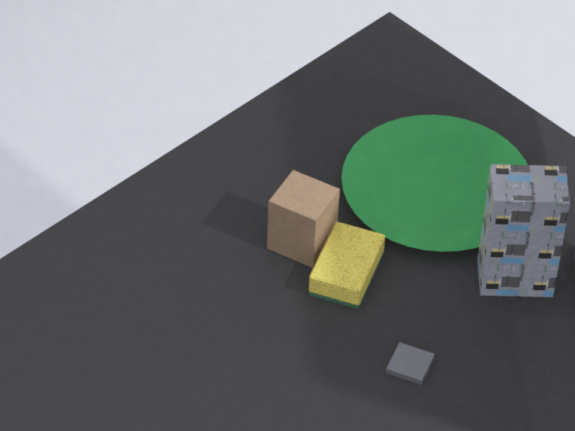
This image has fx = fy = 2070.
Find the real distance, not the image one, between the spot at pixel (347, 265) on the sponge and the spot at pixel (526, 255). It comes to 22 centimetres.
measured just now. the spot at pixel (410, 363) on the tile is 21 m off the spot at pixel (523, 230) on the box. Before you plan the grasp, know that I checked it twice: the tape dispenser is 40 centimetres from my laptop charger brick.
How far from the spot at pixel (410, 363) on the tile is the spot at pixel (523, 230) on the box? I think there's been a mix-up: it looks like 21 centimetres, not 21 m.
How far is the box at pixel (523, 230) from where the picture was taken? Roughly 247 centimetres.
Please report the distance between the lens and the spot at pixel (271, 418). I'd say 242 centimetres.
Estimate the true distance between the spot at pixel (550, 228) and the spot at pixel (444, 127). Estimated: 32 centimetres.
